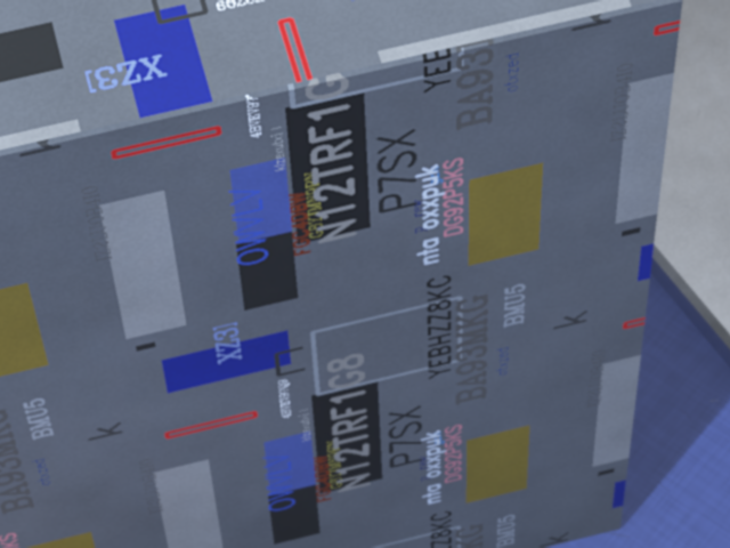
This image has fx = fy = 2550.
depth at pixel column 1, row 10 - 49.3cm.
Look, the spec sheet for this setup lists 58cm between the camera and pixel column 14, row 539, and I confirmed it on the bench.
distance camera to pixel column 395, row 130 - 48.9cm.
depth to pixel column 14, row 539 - 58cm.
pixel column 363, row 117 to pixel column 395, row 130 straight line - 0.9cm.
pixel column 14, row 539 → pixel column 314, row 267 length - 11cm.
